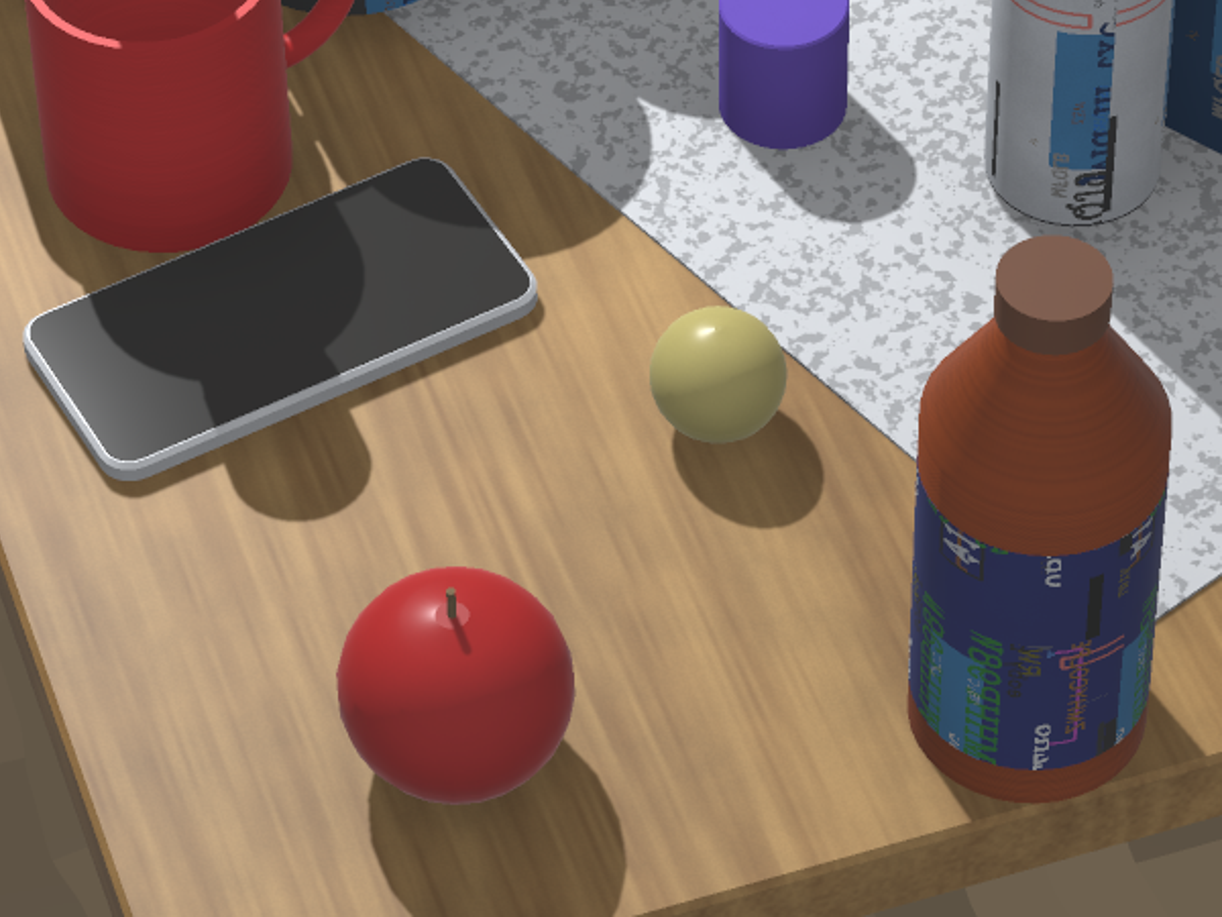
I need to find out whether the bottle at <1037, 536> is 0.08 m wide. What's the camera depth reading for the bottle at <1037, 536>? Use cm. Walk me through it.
True size ≈ 6.5 cm
Opposite edges: (916, 513), (1164, 524)
Size in pixels = sqrt((1164 - 916)^2 + (524 - 513)^2) = 248 px
Focal length ≈ 5670 px
Distance = focal length * true size / size in pixels = 5670 * 6.5 / 248 = 148.6 cm
